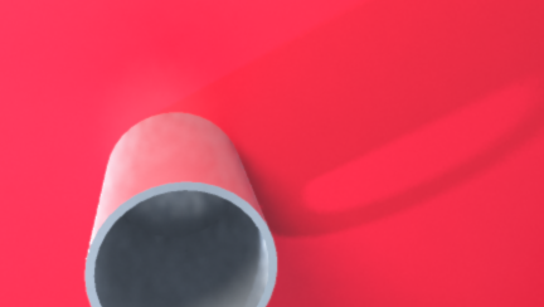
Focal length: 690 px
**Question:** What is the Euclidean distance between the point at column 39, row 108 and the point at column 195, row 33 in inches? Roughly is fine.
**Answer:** 3

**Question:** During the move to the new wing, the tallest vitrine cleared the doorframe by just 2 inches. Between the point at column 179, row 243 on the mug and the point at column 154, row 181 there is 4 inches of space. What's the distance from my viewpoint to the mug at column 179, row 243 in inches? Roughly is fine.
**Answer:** 13

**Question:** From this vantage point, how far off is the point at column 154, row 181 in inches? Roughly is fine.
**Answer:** 9

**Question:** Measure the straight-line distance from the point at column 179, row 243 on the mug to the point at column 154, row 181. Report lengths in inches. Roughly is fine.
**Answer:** 4

